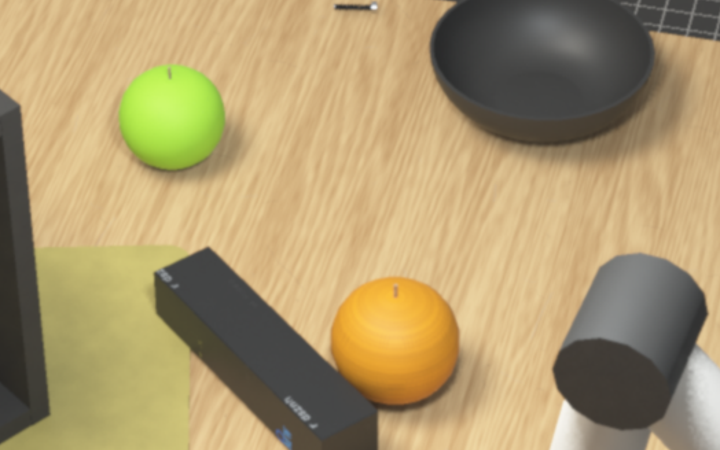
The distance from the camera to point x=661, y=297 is 4.5 feet.
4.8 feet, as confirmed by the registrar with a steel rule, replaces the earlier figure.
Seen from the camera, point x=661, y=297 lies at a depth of 4.8 feet.
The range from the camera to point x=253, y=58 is 7.5 feet.
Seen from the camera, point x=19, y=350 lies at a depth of 6.4 feet.
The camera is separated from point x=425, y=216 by 7.1 feet.
